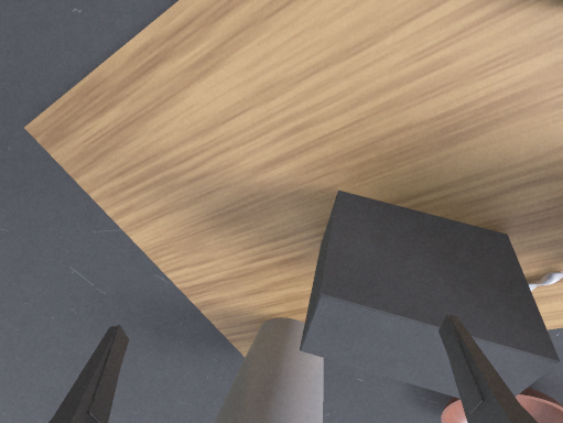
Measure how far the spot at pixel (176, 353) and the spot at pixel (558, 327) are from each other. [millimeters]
Approx. 326 mm.

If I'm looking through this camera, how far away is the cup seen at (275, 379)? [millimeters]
Approx. 244 mm.

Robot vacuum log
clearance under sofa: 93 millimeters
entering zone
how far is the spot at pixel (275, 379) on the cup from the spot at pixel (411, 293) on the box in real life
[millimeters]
Approx. 132 mm.

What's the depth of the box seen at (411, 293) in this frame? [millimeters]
Approx. 156 mm.

